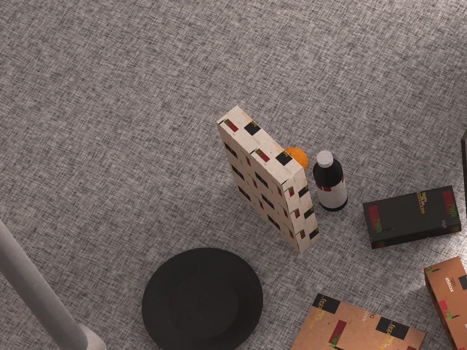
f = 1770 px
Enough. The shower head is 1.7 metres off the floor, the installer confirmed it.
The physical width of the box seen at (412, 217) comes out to 0.09 metres.
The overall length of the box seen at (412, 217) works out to 0.17 metres.
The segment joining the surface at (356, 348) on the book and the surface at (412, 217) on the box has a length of 0.28 metres.
